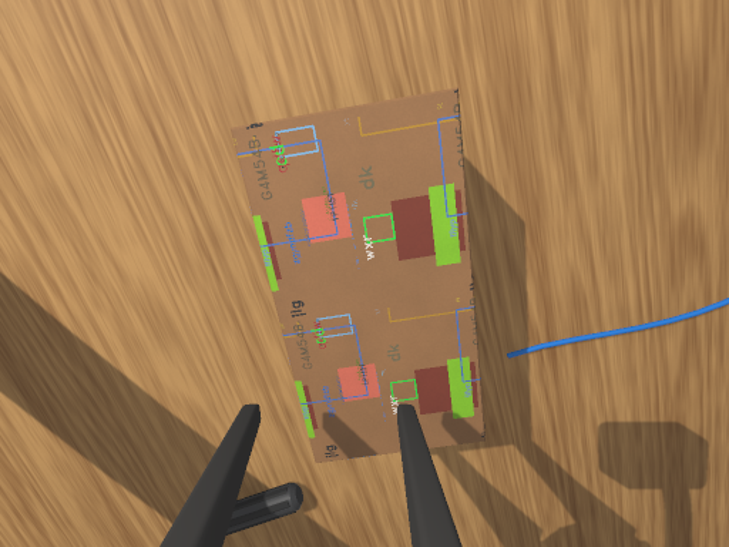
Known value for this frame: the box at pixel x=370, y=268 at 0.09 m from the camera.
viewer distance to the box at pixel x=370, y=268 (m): 0.09
